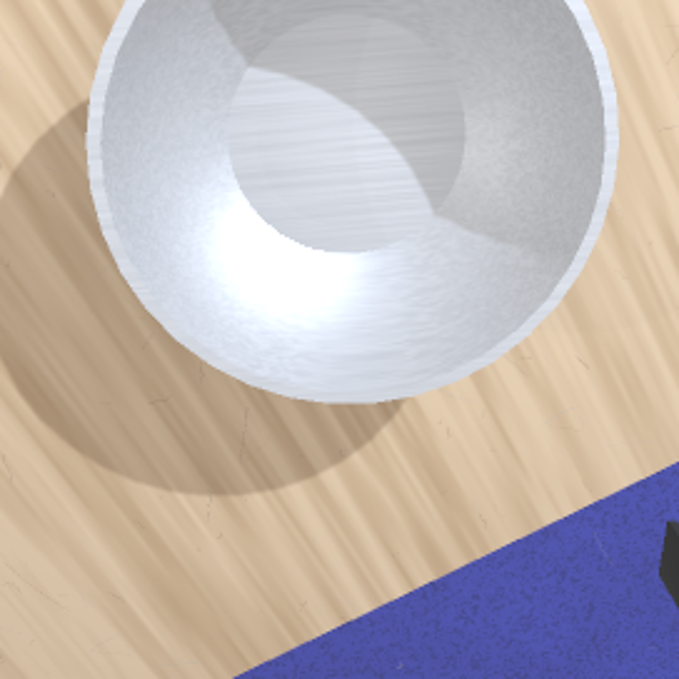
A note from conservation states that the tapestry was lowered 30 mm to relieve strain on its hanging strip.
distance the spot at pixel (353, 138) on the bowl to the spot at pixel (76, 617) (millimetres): 173
